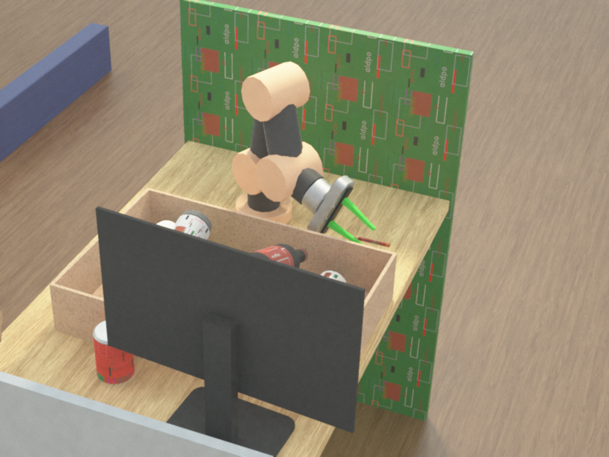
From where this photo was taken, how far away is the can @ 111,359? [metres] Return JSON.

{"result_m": 2.15}

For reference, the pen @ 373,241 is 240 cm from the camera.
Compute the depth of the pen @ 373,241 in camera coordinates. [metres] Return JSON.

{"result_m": 2.4}

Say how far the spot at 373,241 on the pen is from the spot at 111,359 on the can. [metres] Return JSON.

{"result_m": 0.62}

